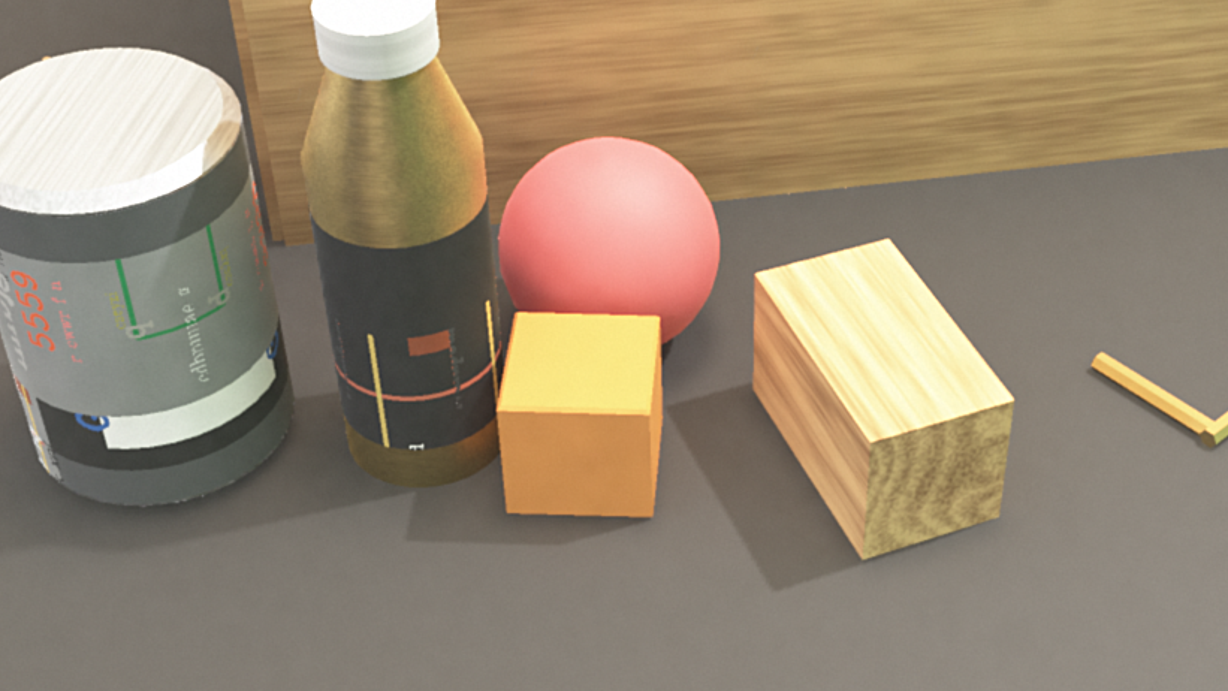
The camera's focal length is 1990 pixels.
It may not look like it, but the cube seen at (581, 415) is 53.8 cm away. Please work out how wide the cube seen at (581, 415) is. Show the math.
Depth = 53.8 cm, as given
Opposite edges: (497, 412), (661, 416)
Size in the image = √((661 - 497)² + (416 - 412)²) = 164 px
True size = depth · size in the image / focal length = 53.8 · 164 / 1990 = 4.4 cm
